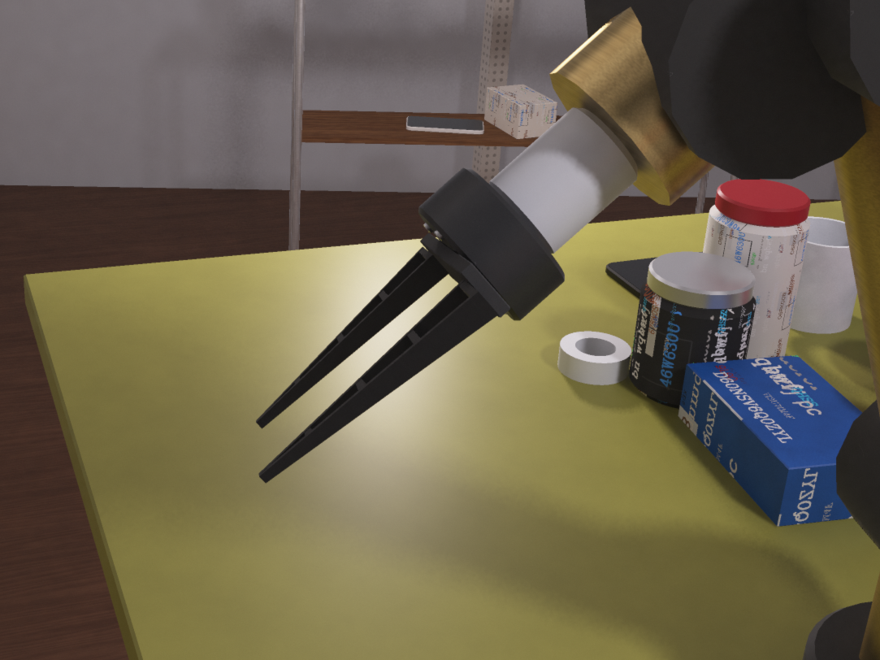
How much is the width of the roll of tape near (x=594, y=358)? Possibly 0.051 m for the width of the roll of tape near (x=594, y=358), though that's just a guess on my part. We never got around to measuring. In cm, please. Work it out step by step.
Distance from the camera: about 107.2 cm
Endpoints: (559, 354), (628, 362)
Size in pixels = sqrt((628 - 559)^2 + (362 - 354)^2) = 69 px
Focal length: about 1390 px
Actual size = distance from the camera * size in pixels / focal length = 107.2 * 69 / 1390 = 5.3 cm
